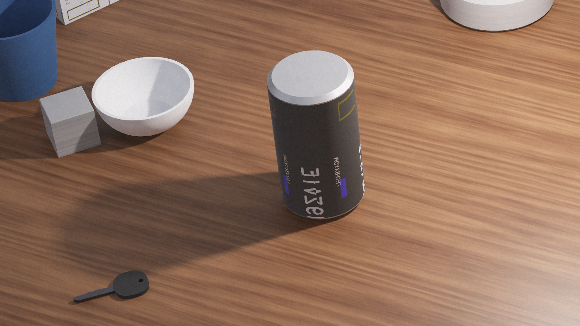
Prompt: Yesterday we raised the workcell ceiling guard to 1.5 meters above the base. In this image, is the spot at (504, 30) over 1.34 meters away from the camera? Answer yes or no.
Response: yes

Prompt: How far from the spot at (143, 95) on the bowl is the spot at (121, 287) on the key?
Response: Taking depth into account, the spot at (121, 287) on the key and the spot at (143, 95) on the bowl are 0.23 meters apart.

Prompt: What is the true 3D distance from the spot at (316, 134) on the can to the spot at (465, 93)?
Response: From the spot at (316, 134) on the can to the spot at (465, 93) it is 0.21 meters.

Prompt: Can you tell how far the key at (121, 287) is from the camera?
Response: Measured from the camera, the key at (121, 287) is 1.42 meters away.

